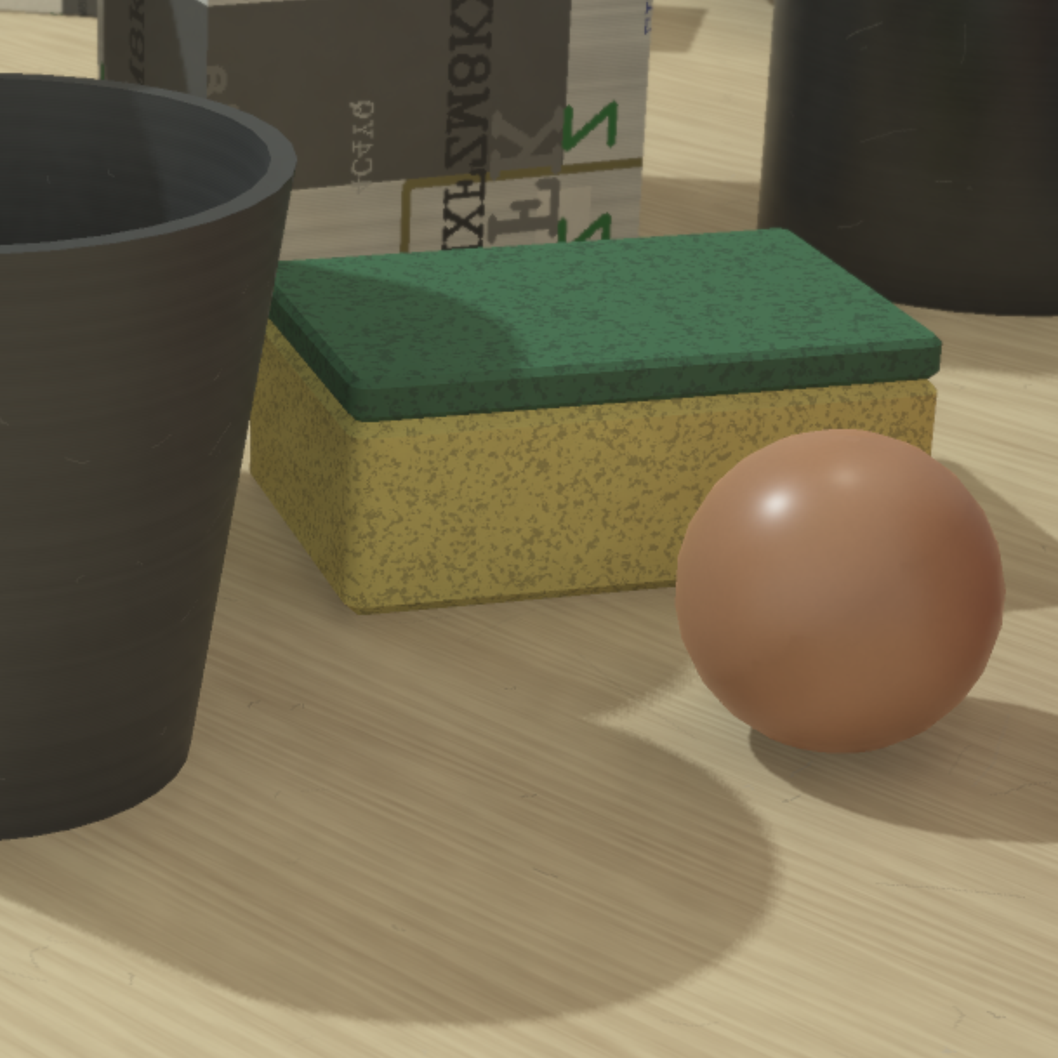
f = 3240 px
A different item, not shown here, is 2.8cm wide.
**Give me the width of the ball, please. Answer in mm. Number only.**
39

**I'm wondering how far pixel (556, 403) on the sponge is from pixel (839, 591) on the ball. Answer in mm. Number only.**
65

